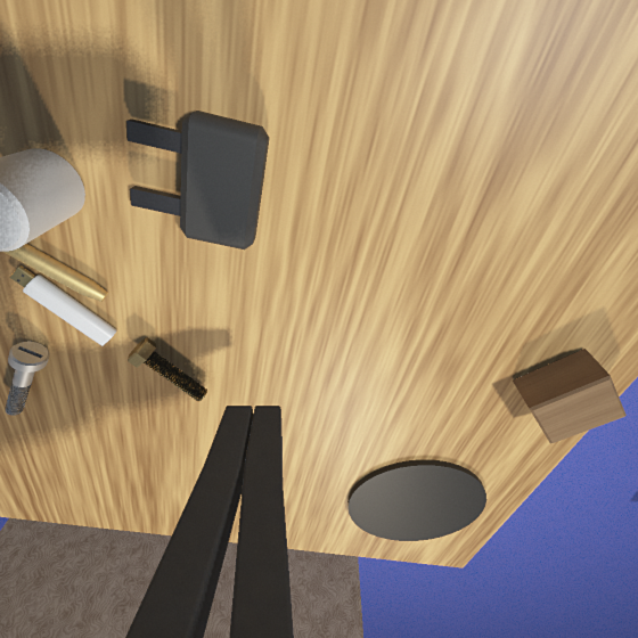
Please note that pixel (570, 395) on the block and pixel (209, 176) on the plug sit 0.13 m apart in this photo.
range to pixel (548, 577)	1.31 m
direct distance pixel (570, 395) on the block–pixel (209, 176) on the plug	0.13 m
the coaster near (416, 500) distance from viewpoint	0.18 m
